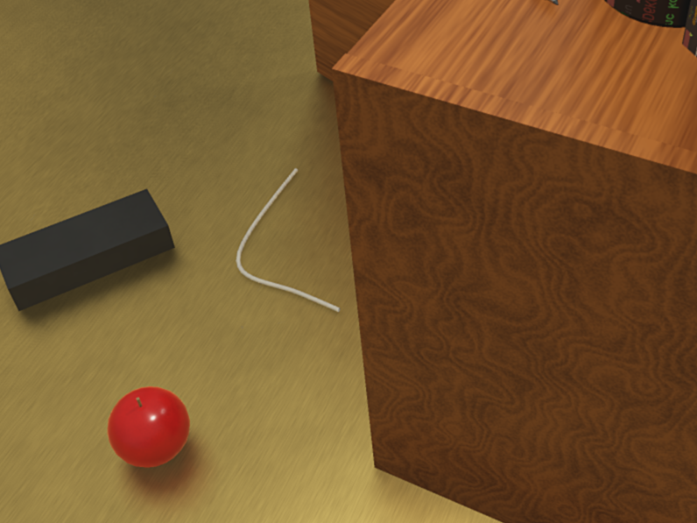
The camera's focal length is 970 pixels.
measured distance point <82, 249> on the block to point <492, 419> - 474 millimeters
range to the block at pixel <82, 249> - 959 millimeters
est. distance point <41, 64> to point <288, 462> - 666 millimeters
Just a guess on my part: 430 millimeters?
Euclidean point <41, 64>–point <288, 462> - 666 millimeters
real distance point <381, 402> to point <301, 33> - 649 millimeters
